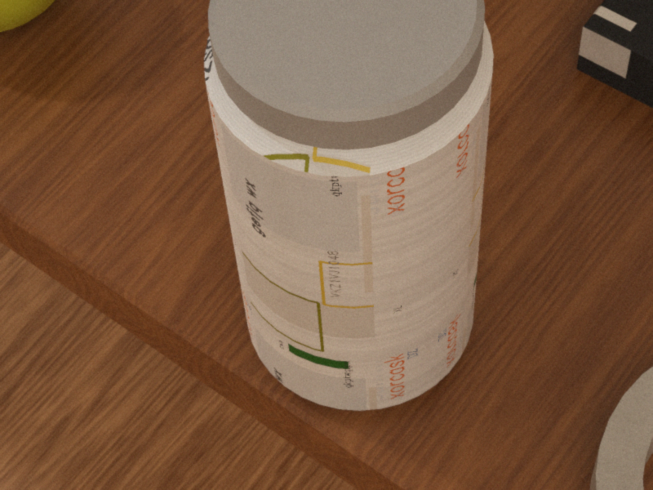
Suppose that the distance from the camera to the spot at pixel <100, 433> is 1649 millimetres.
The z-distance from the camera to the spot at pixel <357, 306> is 499 millimetres.
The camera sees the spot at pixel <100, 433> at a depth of 1649 millimetres.
